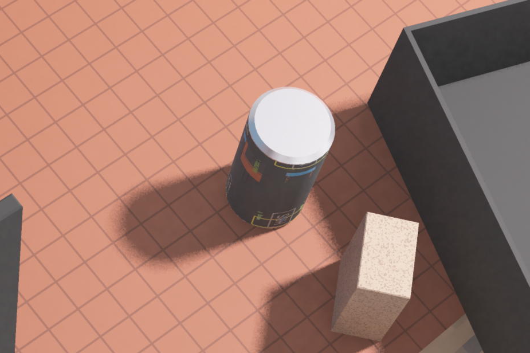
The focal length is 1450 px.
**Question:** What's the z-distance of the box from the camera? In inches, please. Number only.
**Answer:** 42.2

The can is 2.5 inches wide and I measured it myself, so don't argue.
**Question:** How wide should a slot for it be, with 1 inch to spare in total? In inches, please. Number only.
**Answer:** 3.5

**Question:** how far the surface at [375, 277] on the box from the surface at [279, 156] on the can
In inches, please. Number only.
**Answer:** 4.4

